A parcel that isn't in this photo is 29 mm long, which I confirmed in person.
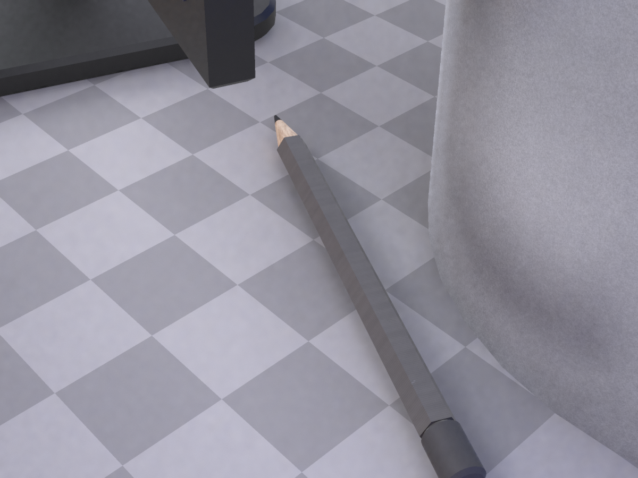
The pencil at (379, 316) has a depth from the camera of 229 mm.
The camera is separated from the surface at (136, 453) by 208 mm.
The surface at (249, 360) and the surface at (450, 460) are 57 mm apart.
